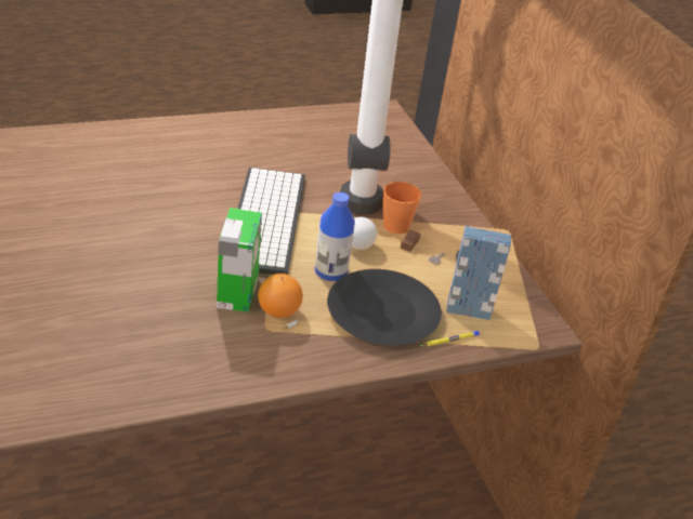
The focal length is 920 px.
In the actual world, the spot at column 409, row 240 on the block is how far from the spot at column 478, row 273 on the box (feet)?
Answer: 0.8
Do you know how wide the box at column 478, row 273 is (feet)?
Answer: 0.3
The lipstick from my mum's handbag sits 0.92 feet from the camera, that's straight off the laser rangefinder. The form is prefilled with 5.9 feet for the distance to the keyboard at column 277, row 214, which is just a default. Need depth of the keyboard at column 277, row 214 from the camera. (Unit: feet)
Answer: 6.4
